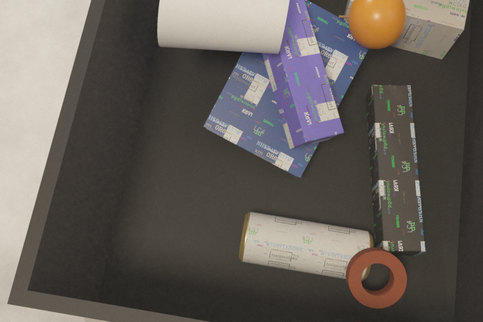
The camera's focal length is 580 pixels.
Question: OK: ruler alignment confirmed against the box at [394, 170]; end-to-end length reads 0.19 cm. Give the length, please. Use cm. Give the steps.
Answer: 0.19 cm can't be right, so I'll go by the picture.
Distance ≈ 63.6 cm
Endpoints: (385, 85), (401, 255)
Apparent span = sqrt((401 - 385)^2 + (255 - 85)^2) = 171 px
Real span = distance * apparent span / focal length = 63.6 * 171 / 580 = 18.8 cm
